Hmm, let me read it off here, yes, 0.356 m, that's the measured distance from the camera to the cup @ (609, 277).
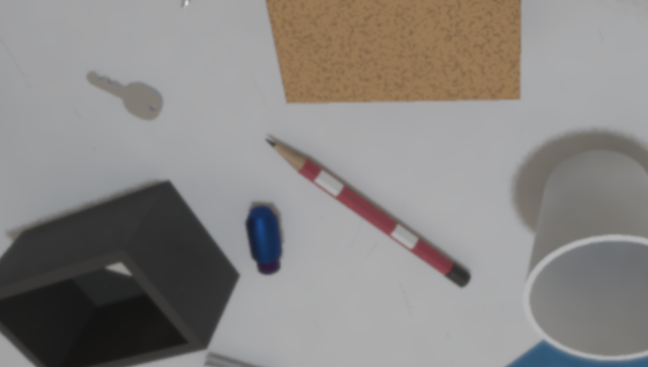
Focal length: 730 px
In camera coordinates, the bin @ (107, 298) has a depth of 0.5 m.
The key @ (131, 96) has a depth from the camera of 0.395 m.
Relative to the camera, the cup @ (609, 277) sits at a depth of 0.356 m.
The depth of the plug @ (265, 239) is 0.415 m.
